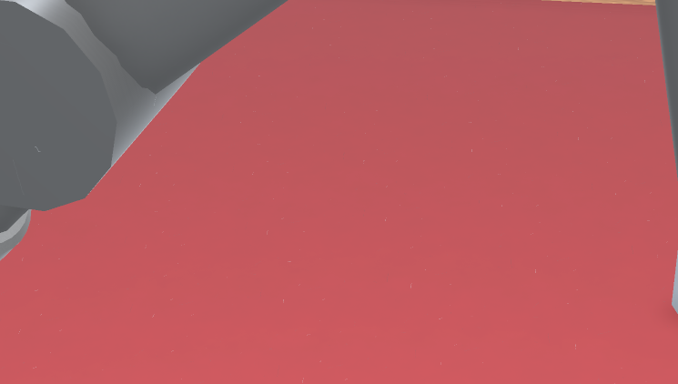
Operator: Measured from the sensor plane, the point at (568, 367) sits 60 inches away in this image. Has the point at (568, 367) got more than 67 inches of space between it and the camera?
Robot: no
